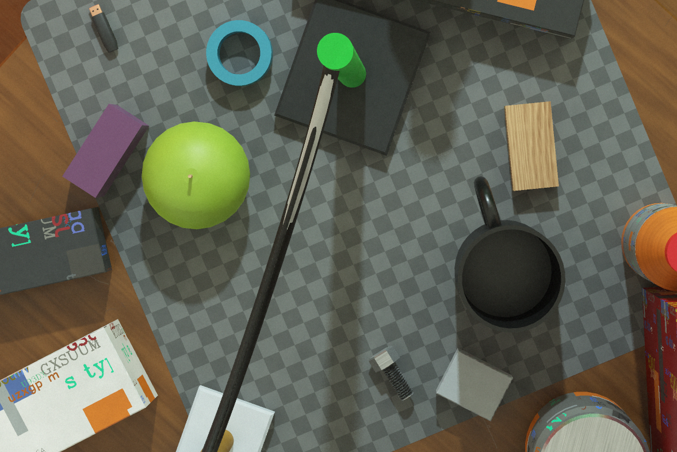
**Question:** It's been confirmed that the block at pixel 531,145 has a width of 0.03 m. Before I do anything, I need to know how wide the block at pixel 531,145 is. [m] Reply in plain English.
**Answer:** 0.03 m

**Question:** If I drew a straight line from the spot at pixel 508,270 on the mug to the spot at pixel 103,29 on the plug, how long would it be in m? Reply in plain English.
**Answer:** 0.31 m

